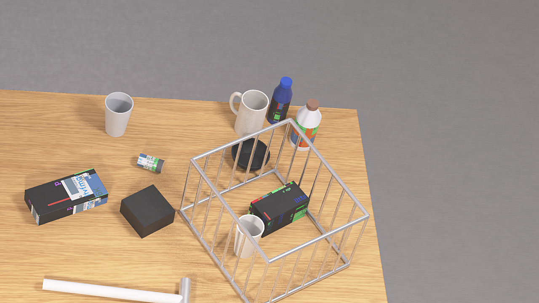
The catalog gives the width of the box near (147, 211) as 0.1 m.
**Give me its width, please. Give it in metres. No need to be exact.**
0.1 m

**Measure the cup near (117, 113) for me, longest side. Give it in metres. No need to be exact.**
approx. 0.1 m

